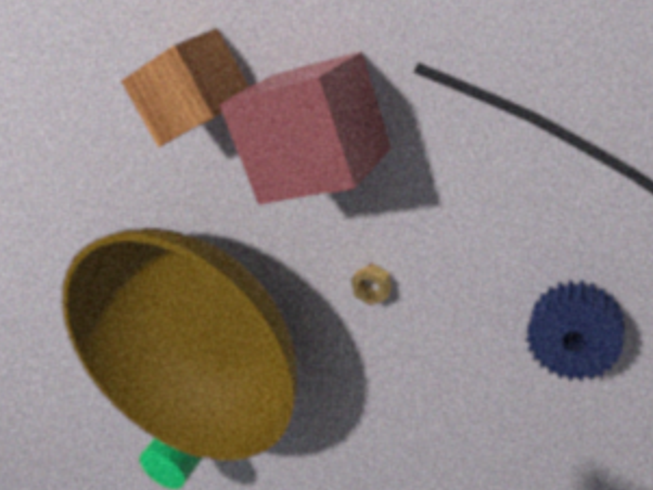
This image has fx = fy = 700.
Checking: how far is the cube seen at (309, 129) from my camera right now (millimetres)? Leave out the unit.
199

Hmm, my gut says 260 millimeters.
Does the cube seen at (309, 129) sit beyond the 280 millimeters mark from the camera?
No

